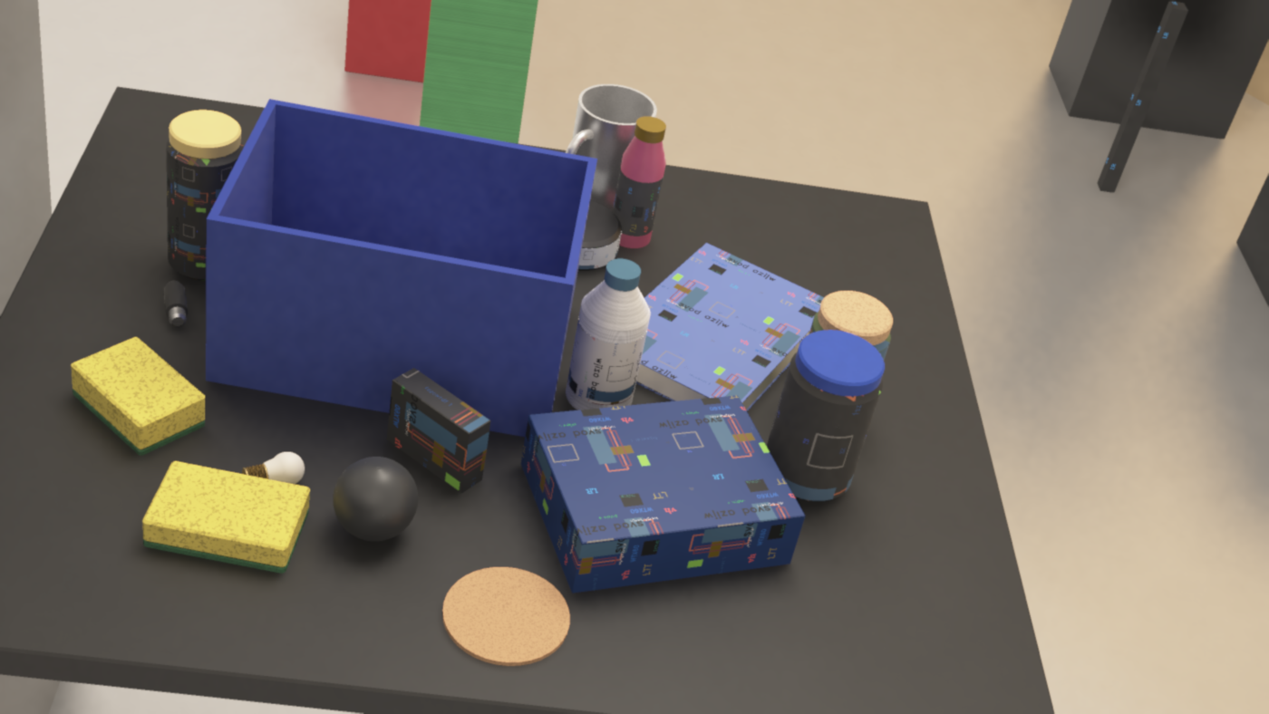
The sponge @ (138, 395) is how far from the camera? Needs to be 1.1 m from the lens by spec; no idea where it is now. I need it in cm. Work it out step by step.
Physical span ~ 10.5 cm
Opposite edges: (94, 354), (183, 435)
Span in pixels = sqrt((183 - 94)**2 + (435 - 354)**2) = 120 px
Focal length ~ 1660 px
Distance from the camera = focal length * physical span / span in pixels = 1660 * 10.5 / 120 = 145.2 cm
